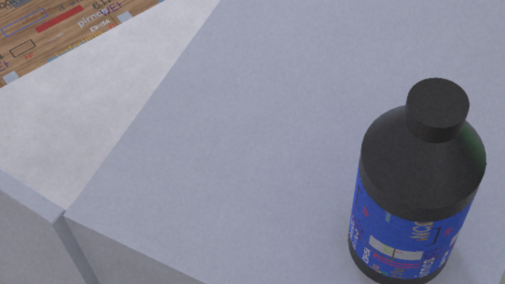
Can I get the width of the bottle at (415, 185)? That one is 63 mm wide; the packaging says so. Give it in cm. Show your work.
True span = 6.3 cm (as stated)
No estimate is needed, so the answer is 6.3 cm.
